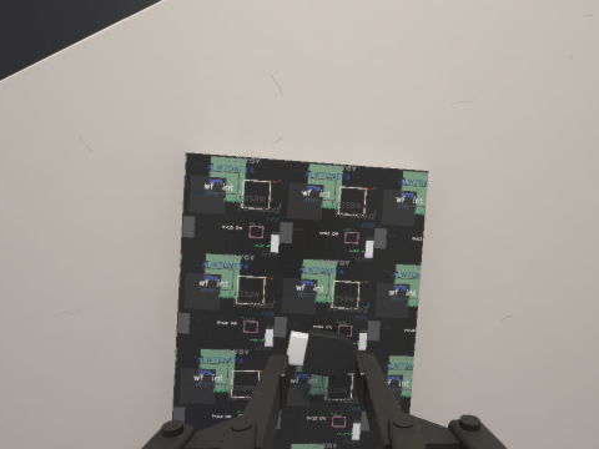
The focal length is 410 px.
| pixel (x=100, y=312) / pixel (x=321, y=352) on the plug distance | 0.145 m |
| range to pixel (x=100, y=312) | 0.275 m |
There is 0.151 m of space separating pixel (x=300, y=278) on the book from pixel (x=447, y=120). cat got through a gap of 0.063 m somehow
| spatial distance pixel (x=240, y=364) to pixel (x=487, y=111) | 0.244 m |
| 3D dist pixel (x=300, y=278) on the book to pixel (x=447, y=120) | 0.151 m |
